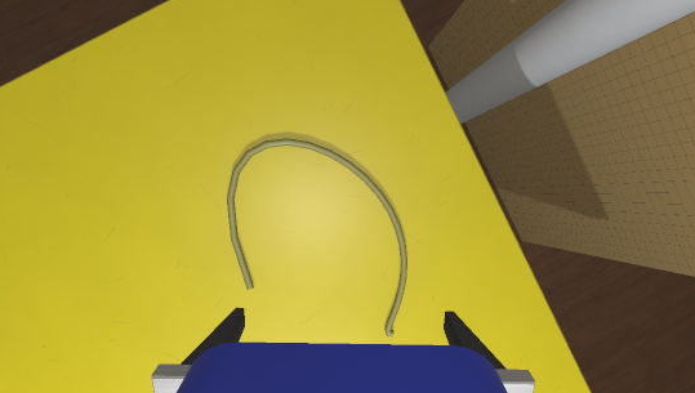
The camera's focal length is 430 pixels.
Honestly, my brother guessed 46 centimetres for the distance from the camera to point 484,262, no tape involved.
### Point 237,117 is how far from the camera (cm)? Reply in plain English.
38.5 cm from the camera.

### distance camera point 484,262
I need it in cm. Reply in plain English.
Estimated at 40.5 cm.

